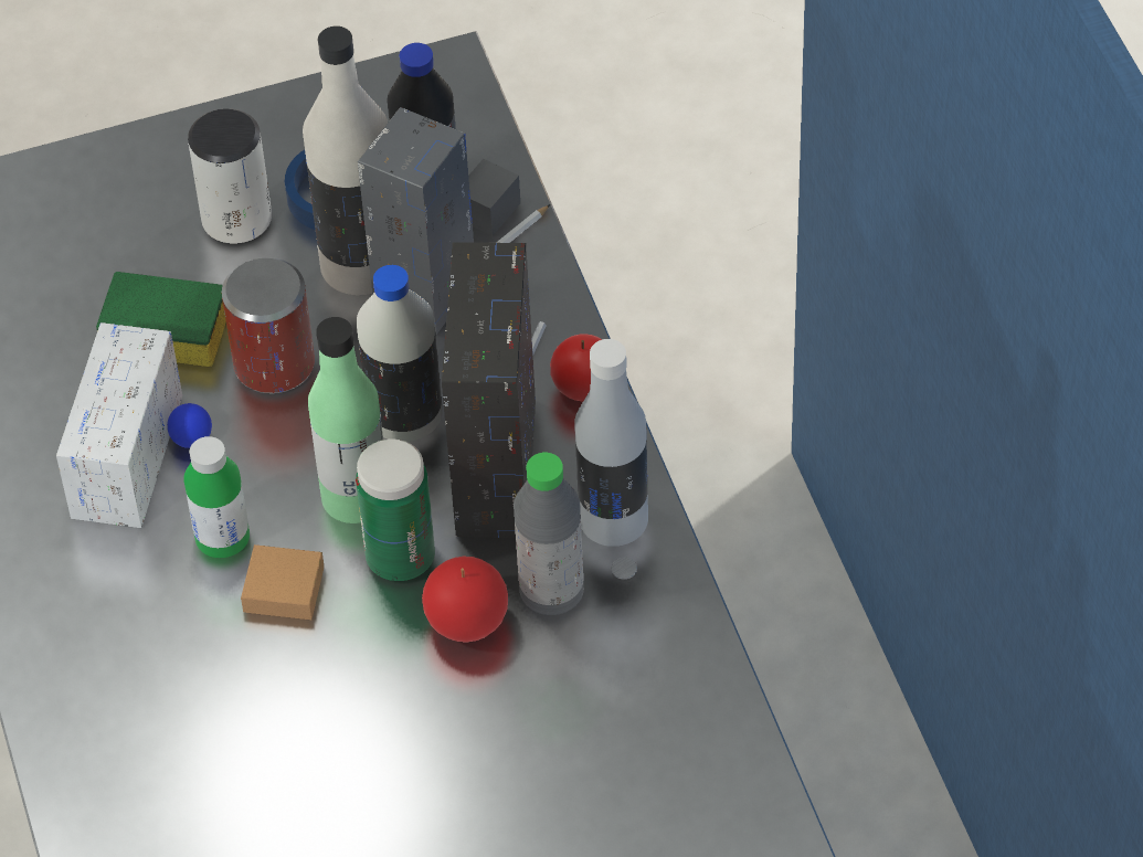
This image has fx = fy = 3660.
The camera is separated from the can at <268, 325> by 10.5 feet.
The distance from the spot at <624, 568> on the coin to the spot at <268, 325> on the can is 1.2 feet.
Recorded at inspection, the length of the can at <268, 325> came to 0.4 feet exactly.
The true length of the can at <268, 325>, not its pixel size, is 0.4 feet.
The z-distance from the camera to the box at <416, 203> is 10.2 feet.
